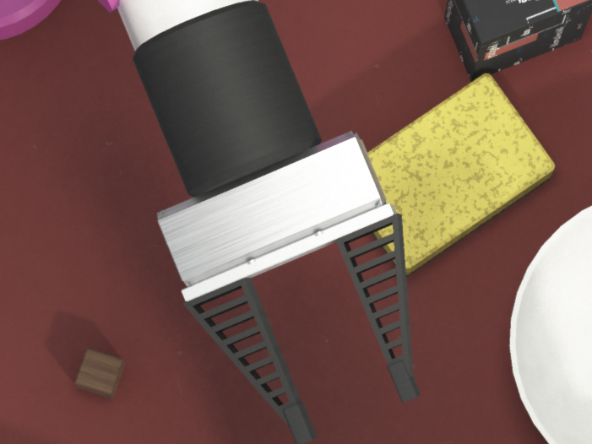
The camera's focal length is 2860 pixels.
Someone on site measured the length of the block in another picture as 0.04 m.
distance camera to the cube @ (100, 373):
1.59 m.
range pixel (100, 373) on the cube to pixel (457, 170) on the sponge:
0.23 m.
